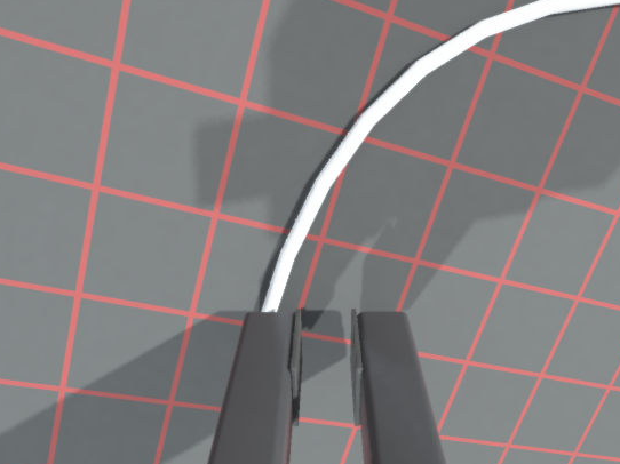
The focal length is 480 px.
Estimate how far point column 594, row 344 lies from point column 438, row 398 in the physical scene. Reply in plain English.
They're about 5.6 cm apart.
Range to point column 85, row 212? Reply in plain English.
11.9 cm, roughly.
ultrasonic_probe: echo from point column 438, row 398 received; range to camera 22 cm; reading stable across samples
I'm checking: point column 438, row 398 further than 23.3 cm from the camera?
no
